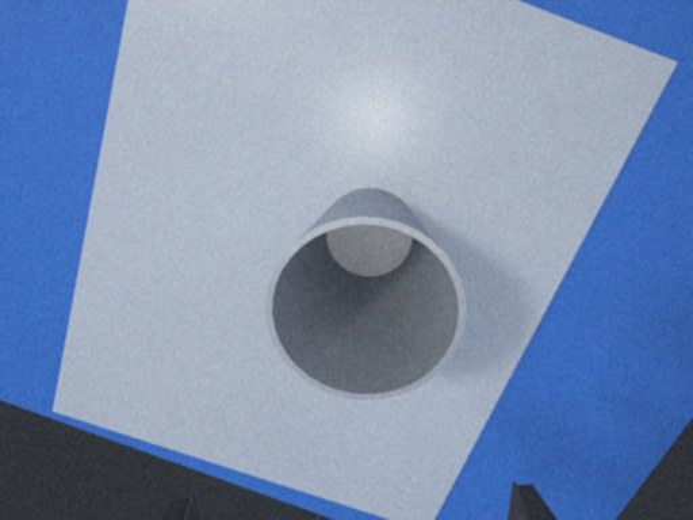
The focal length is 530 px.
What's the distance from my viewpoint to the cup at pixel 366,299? 302 millimetres
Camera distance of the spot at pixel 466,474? 381 millimetres
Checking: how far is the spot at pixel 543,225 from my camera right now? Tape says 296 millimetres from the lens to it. 296 millimetres
